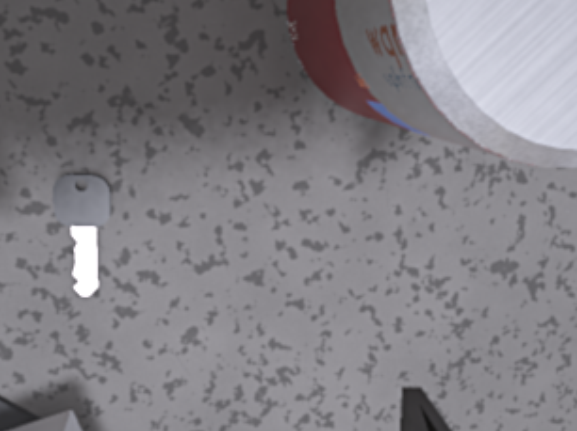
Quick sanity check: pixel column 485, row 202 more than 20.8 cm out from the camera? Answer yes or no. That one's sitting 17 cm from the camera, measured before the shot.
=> No.
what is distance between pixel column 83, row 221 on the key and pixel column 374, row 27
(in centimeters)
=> 9.9 cm.
